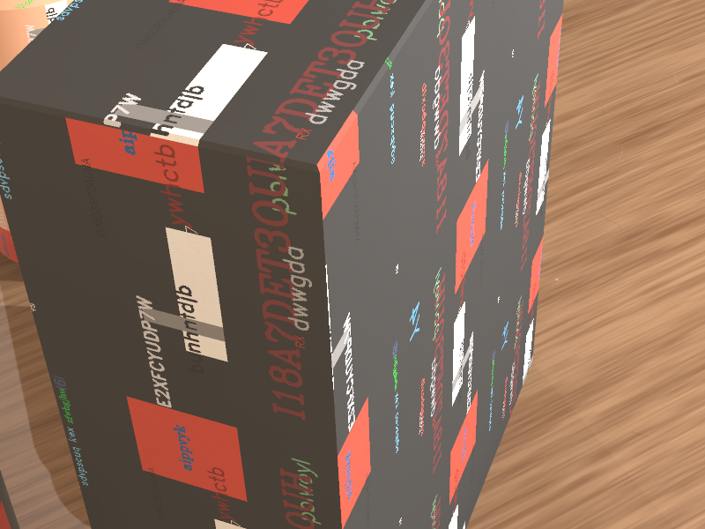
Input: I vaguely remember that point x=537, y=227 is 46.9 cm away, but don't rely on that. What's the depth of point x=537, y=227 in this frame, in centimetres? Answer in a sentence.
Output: It's roughly 40 cm from the lens.
